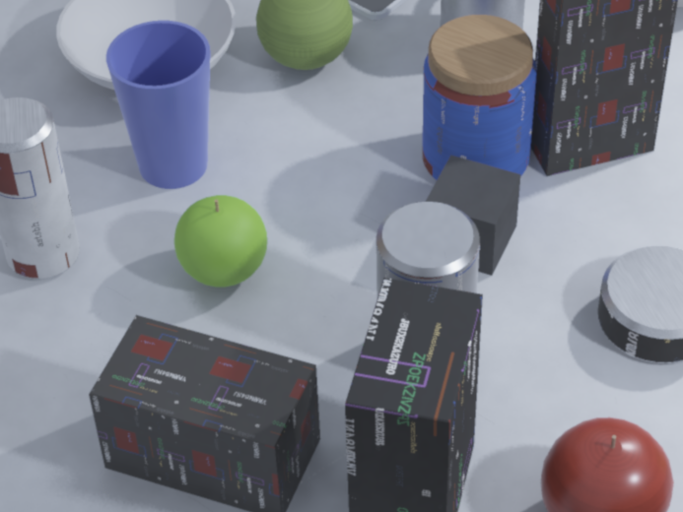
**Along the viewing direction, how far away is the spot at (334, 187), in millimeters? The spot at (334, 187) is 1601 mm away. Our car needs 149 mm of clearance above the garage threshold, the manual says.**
1601 mm

